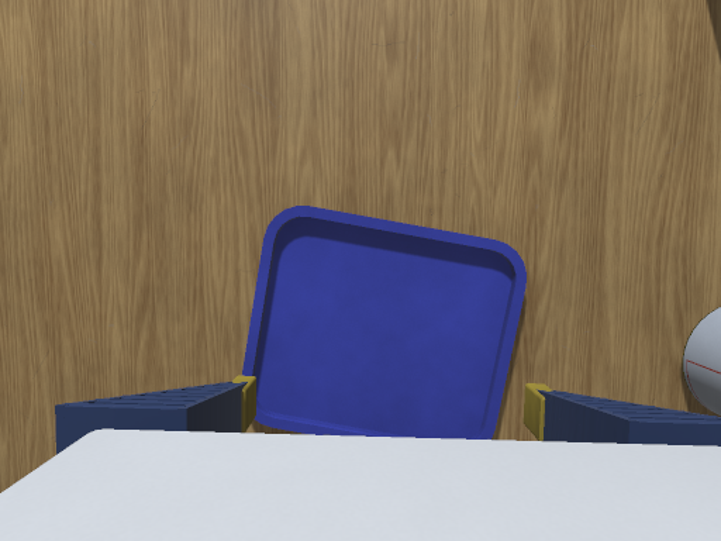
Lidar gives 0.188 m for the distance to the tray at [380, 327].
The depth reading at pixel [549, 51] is 0.179 m.
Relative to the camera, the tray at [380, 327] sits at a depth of 0.188 m.
